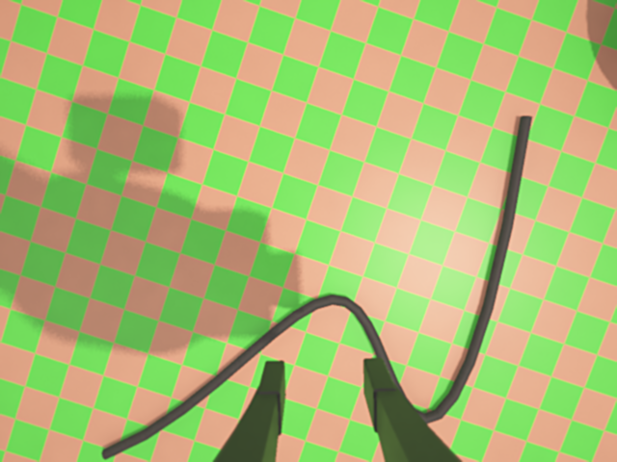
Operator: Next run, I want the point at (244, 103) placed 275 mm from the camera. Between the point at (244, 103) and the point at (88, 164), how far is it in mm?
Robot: 82 mm
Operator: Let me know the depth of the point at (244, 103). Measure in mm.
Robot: 197 mm
